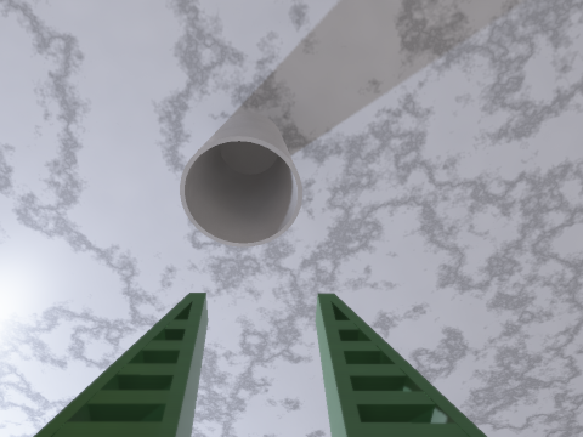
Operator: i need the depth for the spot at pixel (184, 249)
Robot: The depth is 0.399 meters.
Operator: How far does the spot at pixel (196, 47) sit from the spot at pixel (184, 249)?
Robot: Close to 0.177 meters.
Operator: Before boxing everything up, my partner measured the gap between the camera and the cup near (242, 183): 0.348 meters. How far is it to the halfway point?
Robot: That would be 0.174 meters.
